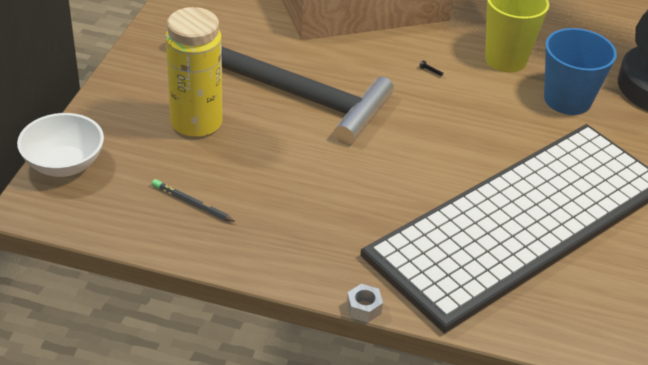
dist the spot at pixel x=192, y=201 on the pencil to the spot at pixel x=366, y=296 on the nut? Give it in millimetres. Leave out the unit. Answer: 226
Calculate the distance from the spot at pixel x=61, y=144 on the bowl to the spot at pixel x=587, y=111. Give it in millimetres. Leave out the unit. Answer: 636
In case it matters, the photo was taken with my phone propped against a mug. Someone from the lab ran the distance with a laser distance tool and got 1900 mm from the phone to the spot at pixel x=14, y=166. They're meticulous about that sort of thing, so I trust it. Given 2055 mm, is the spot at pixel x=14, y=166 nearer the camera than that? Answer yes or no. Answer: Yes
